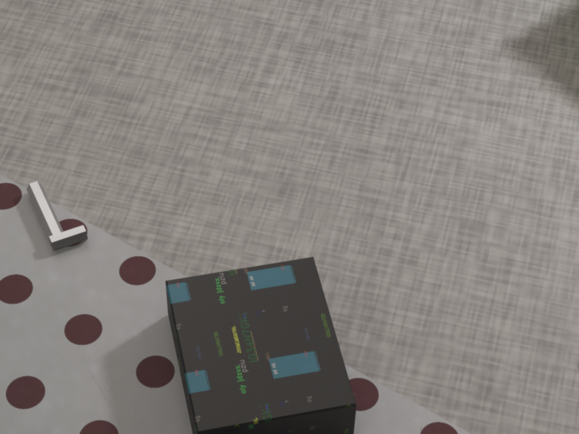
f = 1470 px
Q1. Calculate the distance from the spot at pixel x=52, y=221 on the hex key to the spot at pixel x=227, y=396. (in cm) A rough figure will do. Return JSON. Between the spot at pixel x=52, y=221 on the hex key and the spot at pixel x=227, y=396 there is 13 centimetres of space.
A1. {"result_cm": 13}

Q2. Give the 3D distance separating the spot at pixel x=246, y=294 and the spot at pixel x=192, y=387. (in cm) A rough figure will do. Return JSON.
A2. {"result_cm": 5}

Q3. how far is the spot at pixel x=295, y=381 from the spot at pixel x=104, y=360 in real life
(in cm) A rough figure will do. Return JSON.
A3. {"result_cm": 9}

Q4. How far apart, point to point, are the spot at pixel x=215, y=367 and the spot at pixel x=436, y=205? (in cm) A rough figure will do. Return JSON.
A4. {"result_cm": 14}

